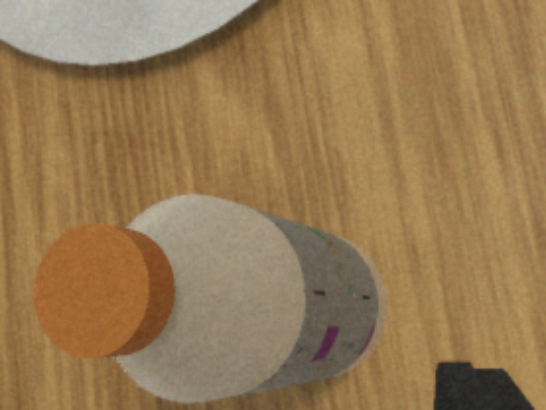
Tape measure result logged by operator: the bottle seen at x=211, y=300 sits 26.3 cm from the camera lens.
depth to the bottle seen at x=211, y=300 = 26.3 cm.
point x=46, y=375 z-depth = 47.1 cm.
